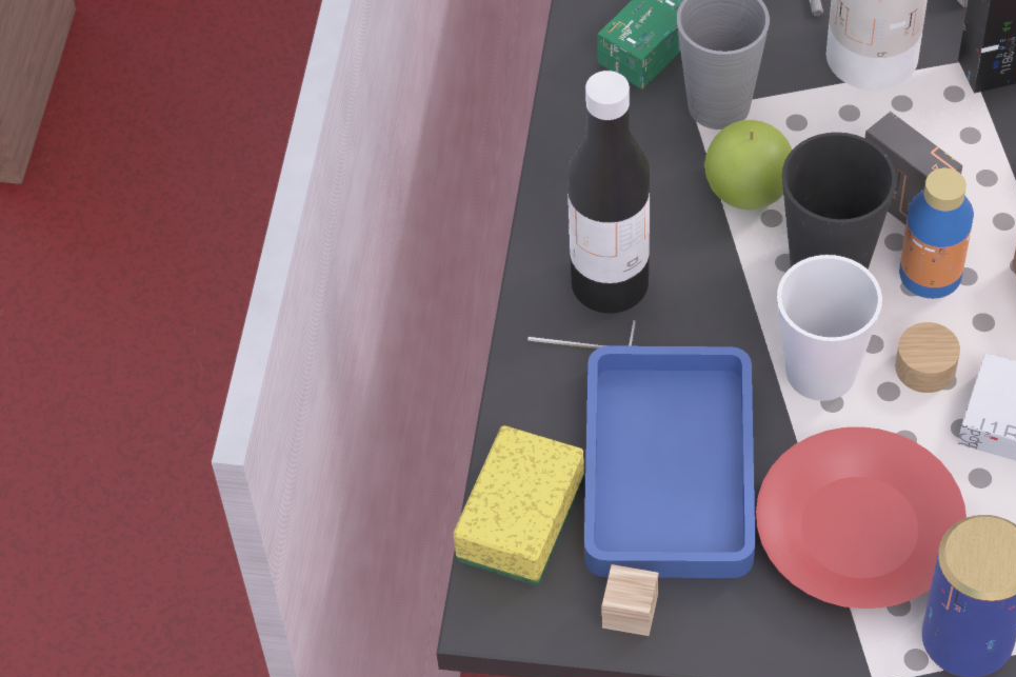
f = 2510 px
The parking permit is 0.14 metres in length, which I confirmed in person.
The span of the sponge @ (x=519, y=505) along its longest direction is 0.11 metres.
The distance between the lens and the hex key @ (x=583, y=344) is 1.9 metres.
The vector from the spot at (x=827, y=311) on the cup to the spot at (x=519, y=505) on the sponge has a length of 0.28 metres.
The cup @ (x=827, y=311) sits 1.88 metres from the camera.
